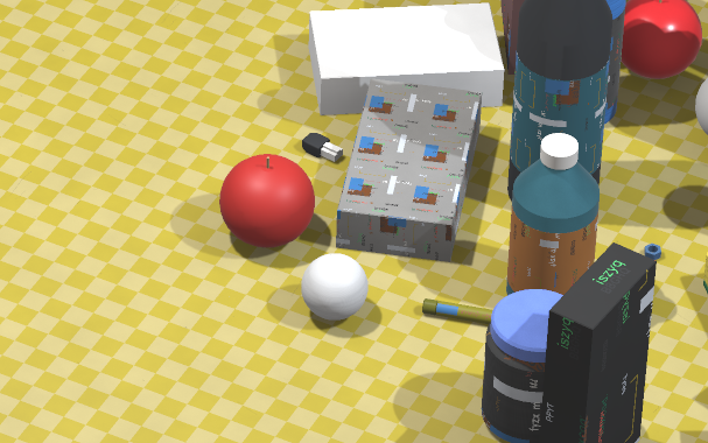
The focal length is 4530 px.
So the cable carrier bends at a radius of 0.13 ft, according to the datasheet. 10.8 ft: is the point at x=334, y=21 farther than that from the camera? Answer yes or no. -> yes
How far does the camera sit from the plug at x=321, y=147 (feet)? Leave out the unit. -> 12.5
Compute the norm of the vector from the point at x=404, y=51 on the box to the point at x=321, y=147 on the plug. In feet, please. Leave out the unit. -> 0.4
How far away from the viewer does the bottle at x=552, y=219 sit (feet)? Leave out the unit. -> 11.8
